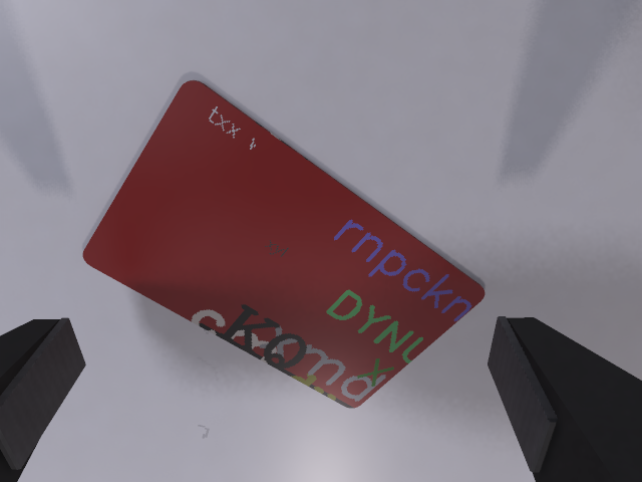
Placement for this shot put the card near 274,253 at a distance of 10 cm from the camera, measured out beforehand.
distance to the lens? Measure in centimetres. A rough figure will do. 10 cm
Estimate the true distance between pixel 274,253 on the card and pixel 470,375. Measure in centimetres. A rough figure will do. approx. 6 cm
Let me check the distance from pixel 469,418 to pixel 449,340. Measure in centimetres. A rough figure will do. approx. 3 cm
